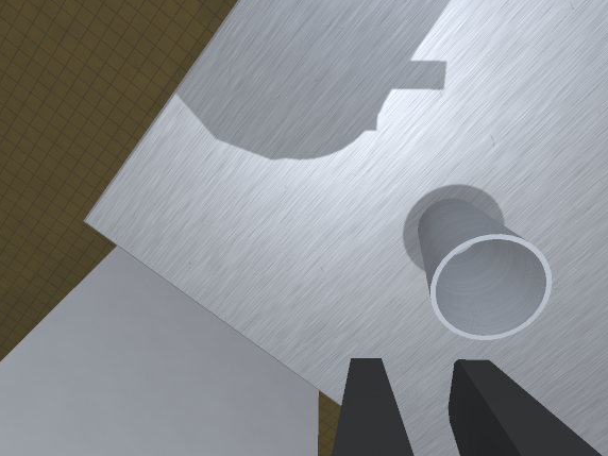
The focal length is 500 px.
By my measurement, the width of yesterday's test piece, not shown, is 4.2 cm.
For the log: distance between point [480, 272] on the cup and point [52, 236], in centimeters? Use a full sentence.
Measured in 3D, the distance from point [480, 272] on the cup to point [52, 236] is 129 cm.
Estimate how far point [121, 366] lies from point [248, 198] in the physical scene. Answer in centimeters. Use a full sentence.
The vector from point [248, 198] to point [121, 366] has a length of 51.1 cm.
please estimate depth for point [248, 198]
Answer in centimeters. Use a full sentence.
The range from the camera to point [248, 198] is 37.7 cm.
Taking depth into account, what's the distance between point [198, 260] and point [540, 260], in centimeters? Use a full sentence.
Point [198, 260] and point [540, 260] are 24.4 cm apart.
